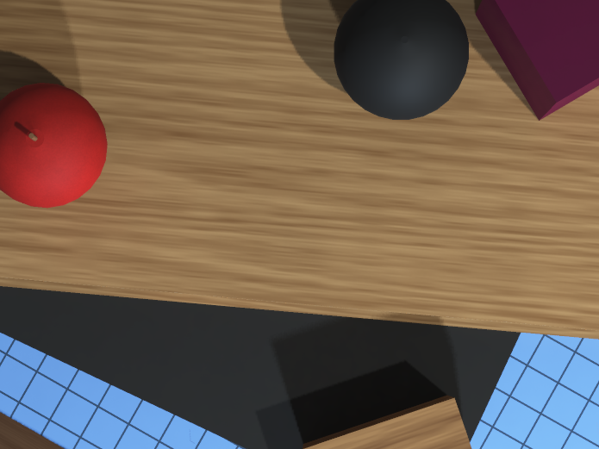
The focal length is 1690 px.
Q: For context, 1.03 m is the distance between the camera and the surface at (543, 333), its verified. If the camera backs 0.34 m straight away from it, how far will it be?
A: 1.37 m.
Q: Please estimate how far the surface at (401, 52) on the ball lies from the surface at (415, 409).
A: 0.29 m.
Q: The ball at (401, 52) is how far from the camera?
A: 0.77 m.
